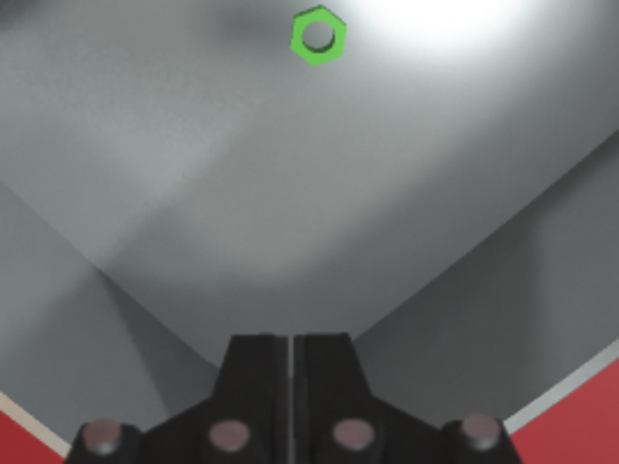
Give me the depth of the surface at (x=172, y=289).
roughly 259 mm

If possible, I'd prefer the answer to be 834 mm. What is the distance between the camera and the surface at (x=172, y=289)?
roughly 259 mm

